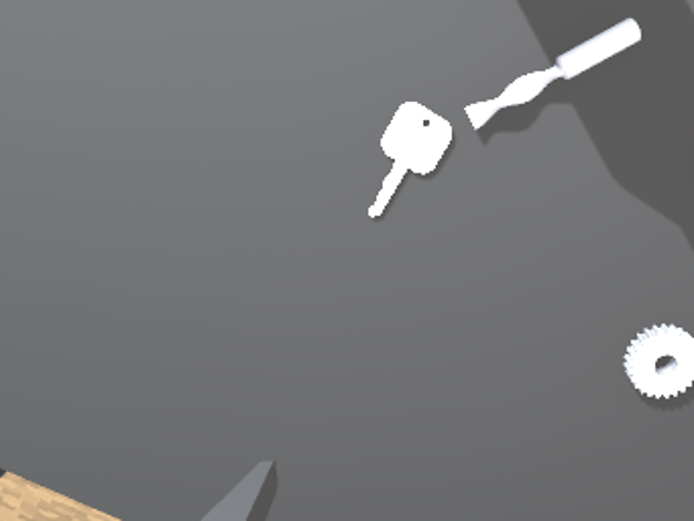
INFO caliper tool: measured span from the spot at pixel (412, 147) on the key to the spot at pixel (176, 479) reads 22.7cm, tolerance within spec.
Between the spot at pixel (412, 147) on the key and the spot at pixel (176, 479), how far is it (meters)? I get 0.227 metres.
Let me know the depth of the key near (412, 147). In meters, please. The depth is 0.309 metres.
